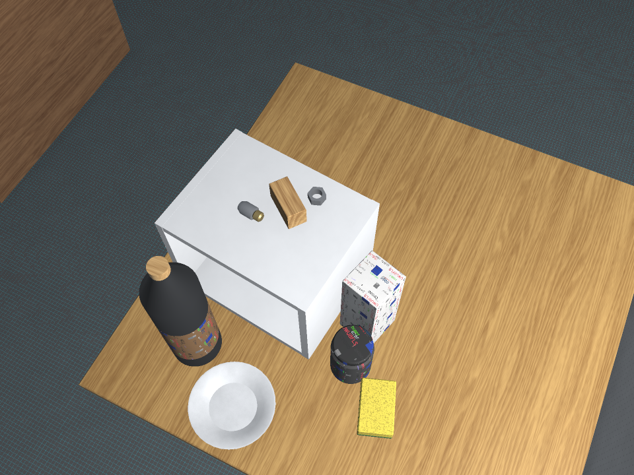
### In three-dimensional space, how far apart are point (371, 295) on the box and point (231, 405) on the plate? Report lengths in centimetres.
about 31.6 centimetres

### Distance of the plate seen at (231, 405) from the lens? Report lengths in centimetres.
about 109 centimetres

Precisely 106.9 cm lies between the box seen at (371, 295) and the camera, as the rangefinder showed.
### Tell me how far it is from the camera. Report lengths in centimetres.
106.9 centimetres

